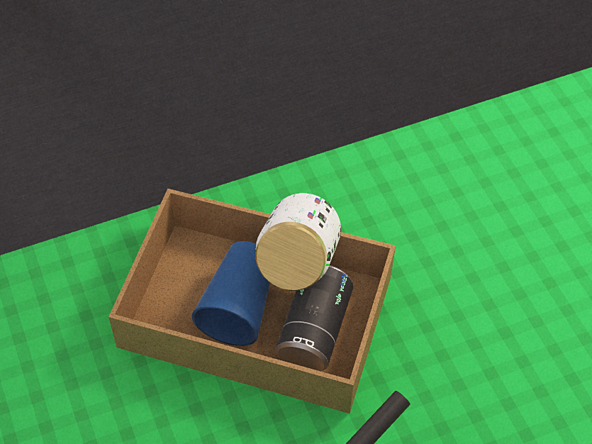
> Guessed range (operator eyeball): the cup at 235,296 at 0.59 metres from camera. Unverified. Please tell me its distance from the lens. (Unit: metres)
1.27 metres from the camera.
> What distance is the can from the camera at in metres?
1.27 metres, roughly.
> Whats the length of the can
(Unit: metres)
0.13 metres or so.
